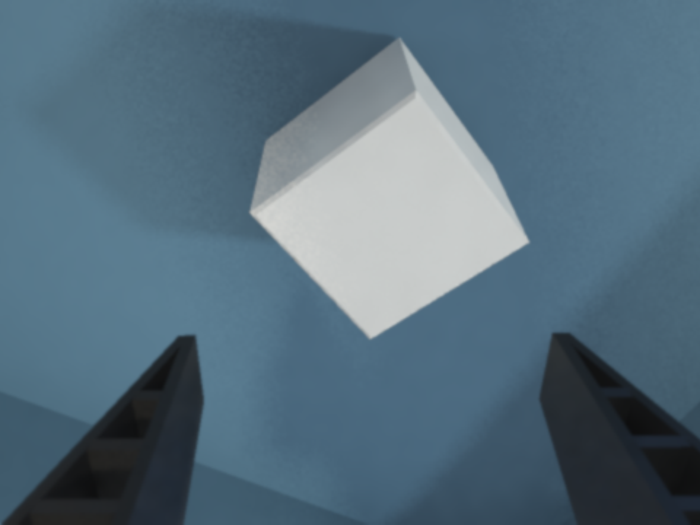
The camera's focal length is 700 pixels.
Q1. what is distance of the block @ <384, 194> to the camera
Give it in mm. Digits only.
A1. 165

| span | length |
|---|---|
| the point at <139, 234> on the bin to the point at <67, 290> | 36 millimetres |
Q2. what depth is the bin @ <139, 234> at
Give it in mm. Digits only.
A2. 227

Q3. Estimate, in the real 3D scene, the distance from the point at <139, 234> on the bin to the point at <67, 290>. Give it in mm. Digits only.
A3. 36

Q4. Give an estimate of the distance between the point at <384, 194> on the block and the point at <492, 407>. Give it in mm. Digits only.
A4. 133

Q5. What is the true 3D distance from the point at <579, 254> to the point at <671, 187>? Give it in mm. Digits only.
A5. 34

